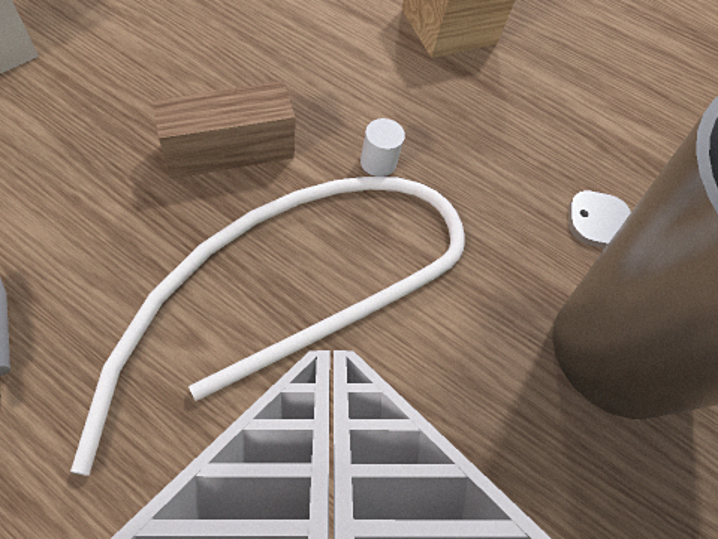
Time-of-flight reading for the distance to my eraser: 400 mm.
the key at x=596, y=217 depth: 245 mm.
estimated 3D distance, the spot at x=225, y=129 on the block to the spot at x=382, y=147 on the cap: 64 mm.
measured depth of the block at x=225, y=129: 217 mm.
